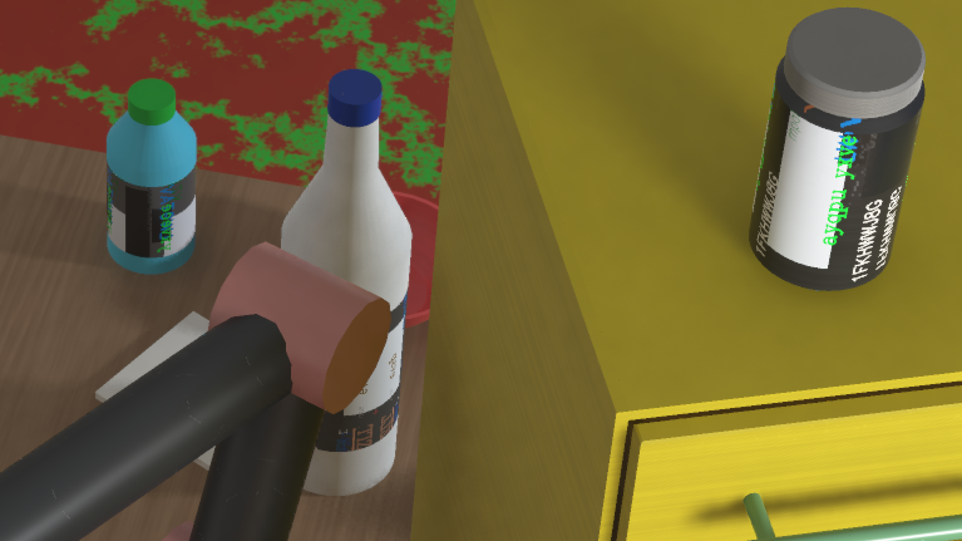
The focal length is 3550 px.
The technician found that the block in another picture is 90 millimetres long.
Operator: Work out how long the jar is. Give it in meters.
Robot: Roughly 0.13 m.
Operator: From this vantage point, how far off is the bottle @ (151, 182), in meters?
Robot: Roughly 2.25 m.
